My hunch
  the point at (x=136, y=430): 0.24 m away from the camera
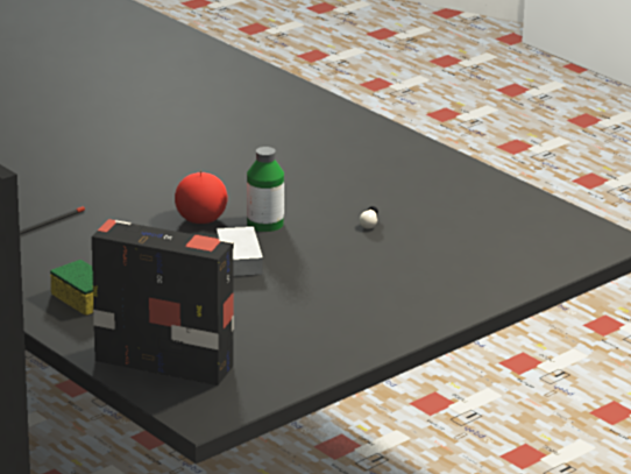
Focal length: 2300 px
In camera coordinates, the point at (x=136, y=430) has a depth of 4.18 m.
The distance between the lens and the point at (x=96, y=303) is 3.16 m.
